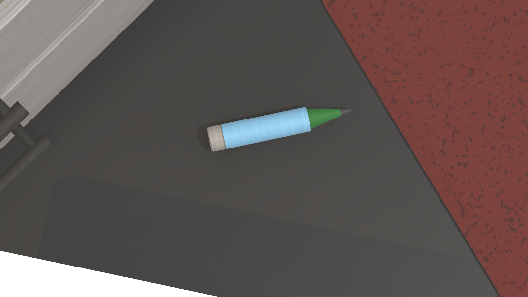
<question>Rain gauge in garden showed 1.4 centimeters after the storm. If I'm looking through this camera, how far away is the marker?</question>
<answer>110.5 centimeters</answer>
